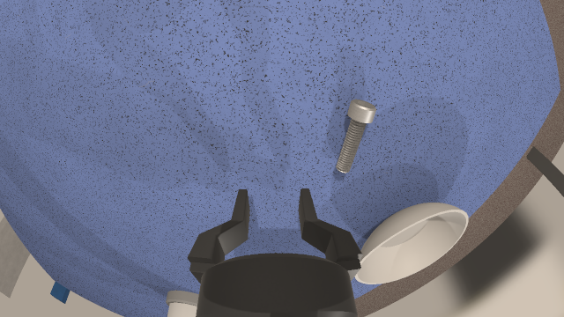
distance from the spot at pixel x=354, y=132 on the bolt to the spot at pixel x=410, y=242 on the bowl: 18.2 cm.
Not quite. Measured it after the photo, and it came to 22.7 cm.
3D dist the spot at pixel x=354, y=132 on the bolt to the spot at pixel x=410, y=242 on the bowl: 22.7 cm.
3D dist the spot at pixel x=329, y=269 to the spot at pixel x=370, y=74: 12.9 cm.
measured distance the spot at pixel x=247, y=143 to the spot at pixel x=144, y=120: 8.7 cm.
